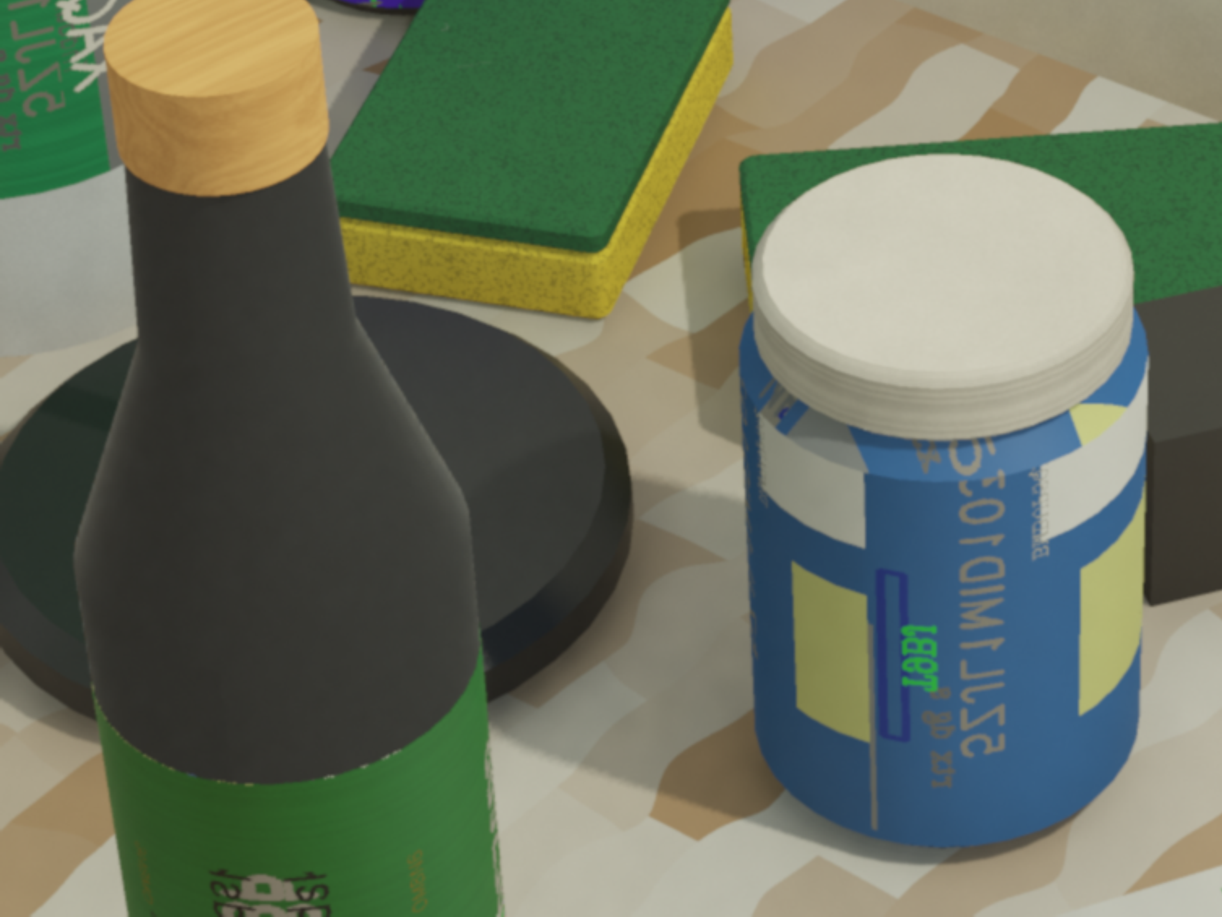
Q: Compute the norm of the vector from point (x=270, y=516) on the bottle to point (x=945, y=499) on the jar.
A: 0.151 meters
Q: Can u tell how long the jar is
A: 0.125 meters
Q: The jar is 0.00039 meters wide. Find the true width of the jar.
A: That 0.00039 meters doesn't fit this picture. I'd estimate 0.07 meters.
